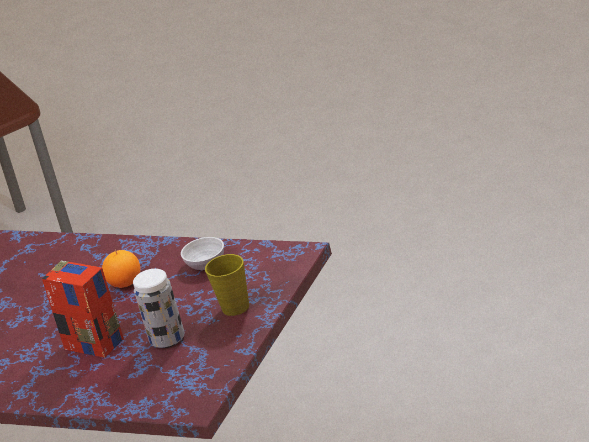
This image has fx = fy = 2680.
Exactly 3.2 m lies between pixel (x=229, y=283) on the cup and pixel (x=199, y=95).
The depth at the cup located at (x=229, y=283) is 6.6 m.
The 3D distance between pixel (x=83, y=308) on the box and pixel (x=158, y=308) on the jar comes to 0.2 m.
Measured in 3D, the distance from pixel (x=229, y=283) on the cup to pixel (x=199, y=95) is 3.2 m.
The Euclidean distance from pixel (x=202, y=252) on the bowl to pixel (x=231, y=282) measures 0.3 m.
